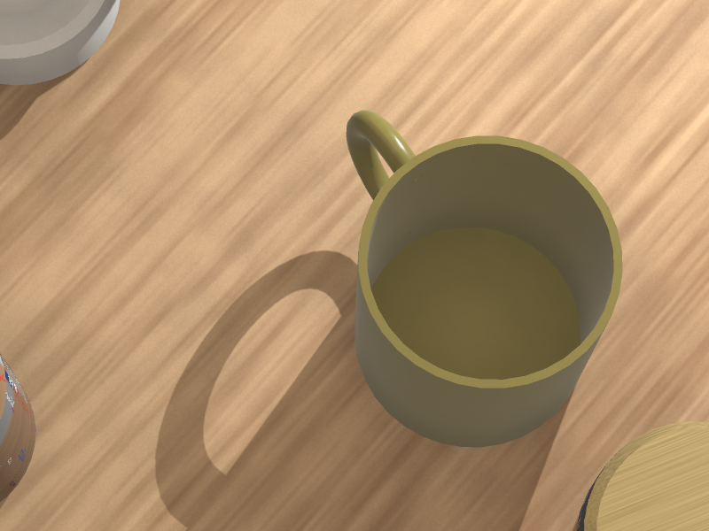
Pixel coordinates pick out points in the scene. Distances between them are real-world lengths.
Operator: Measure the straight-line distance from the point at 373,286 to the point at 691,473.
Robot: 0.143 m
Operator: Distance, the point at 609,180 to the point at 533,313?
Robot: 0.065 m
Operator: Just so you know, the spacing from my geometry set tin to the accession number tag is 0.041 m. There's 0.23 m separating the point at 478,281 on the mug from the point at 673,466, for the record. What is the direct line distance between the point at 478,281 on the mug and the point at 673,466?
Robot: 0.23 m
